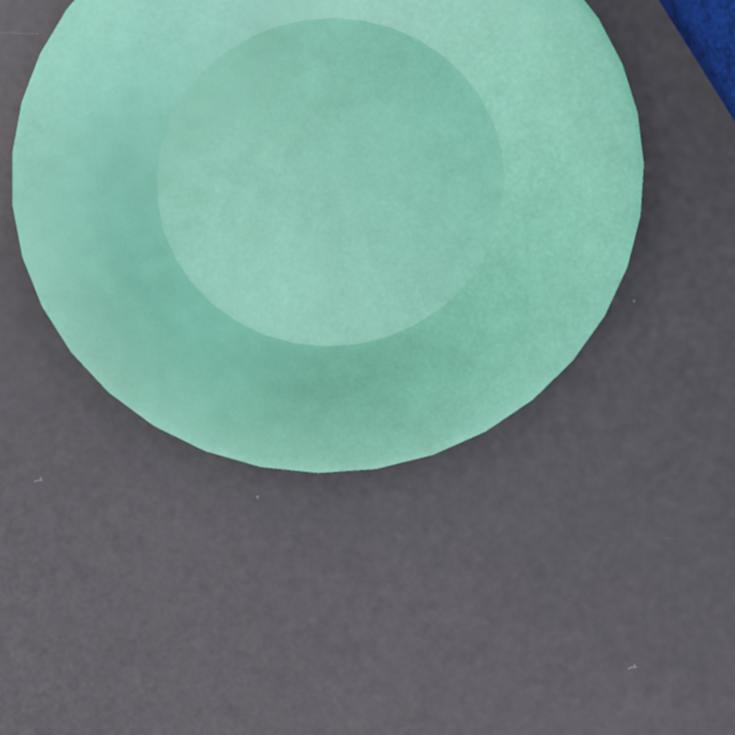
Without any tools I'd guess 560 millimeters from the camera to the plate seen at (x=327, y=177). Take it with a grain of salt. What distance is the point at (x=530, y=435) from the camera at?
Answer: In camera coordinates, the point at (x=530, y=435) has a depth of 435 millimeters.
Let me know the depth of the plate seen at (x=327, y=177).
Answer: Along the camera's viewing axis, the plate seen at (x=327, y=177) is 453 millimeters out.
